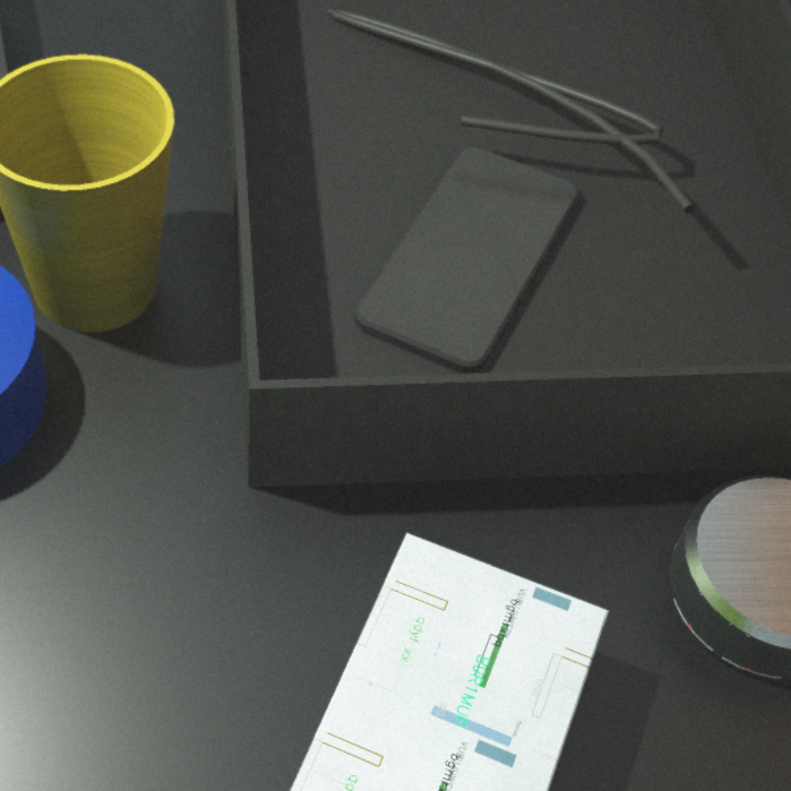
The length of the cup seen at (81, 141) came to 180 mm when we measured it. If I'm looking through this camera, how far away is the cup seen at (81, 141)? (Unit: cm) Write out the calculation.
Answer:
True span = 18.0 cm (given)
Opposite edges: (49, 58), (143, 309)
Span in the image = √((143 - 49)² + (309 - 58)²) = 268 px
Focal length ≈ 1380 px
Depth = focal length · true span / span in the image = 1380 · 18.0 / 268 = 92.7 cm
